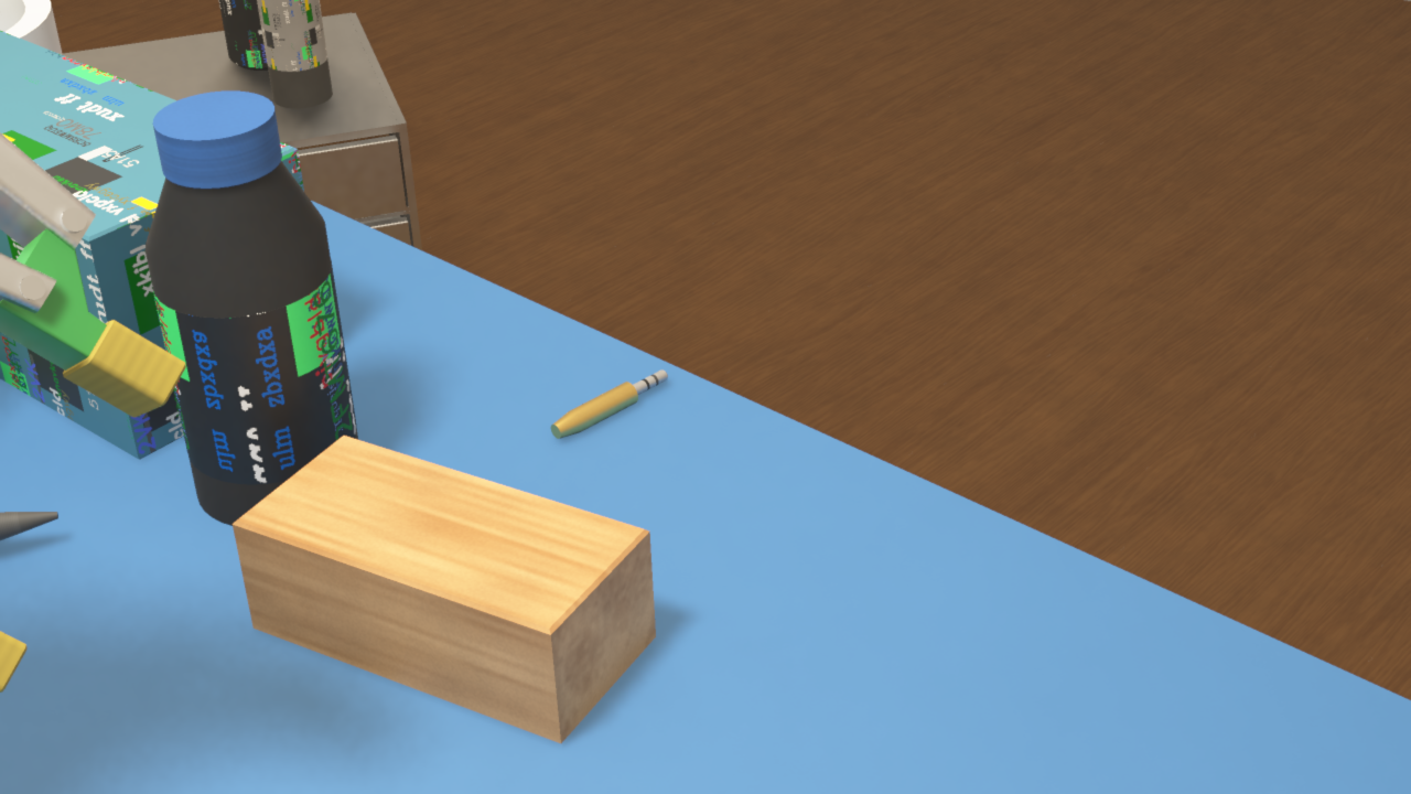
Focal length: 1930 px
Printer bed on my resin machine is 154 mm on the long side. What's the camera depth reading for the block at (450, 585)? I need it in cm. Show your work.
Actual size ~ 5.4 cm
Edges: (405, 684), (482, 478)
Size in pixels = sqrt((482 - 405)**2 + (684 - 478)**2) = 220 px
Depth = focal length * actual size / size in pixels = 1930 * 5.4 / 220 = 47.4 cm
